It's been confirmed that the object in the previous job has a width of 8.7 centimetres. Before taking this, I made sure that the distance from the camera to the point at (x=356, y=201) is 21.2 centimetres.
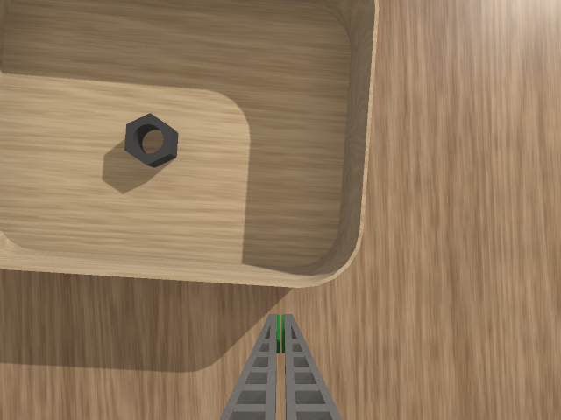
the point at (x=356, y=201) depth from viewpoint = 21.2 centimetres
